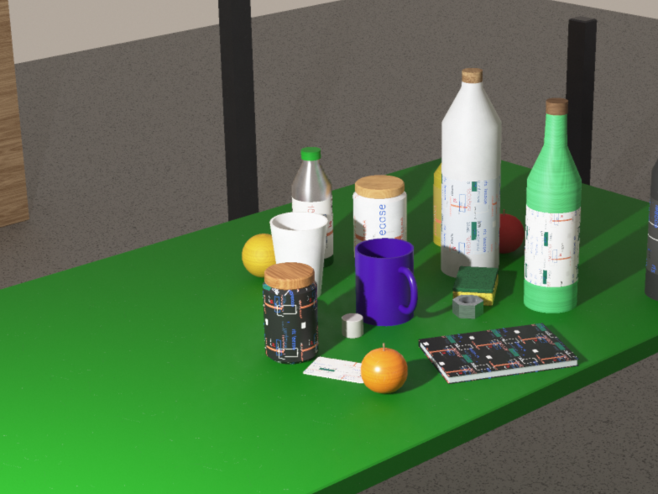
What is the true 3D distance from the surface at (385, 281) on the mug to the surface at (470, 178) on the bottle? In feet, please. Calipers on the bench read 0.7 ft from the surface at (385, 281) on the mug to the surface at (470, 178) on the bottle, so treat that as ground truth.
0.7 ft
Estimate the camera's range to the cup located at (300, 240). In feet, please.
About 6.4 ft
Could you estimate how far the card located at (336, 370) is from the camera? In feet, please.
About 5.9 ft
